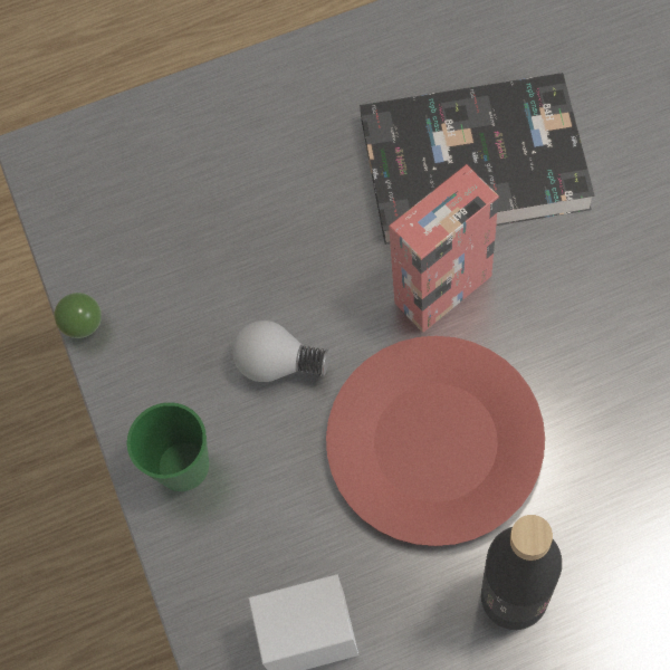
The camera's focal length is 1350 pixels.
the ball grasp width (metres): 0.041
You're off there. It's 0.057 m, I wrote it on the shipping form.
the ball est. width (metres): 0.057
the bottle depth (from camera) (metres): 1.42
